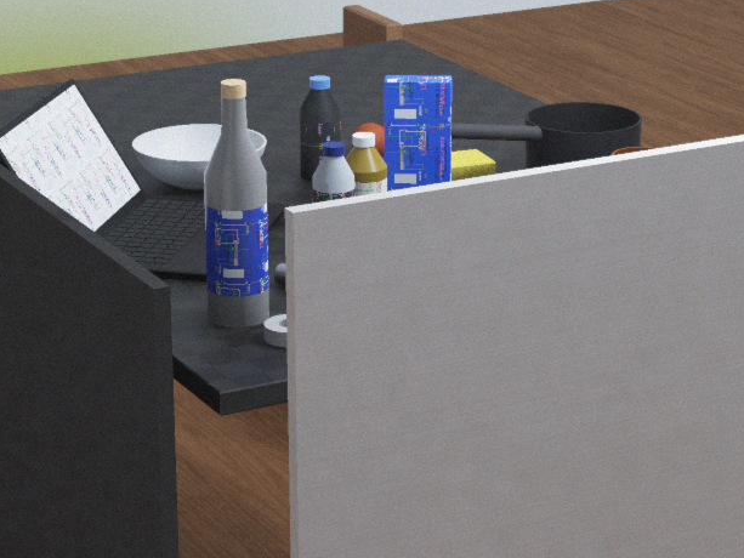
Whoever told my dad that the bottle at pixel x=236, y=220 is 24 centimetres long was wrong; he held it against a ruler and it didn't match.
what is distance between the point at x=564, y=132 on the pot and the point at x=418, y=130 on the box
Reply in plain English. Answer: Approximately 24 centimetres.
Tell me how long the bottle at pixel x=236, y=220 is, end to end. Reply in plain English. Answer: 31 centimetres.
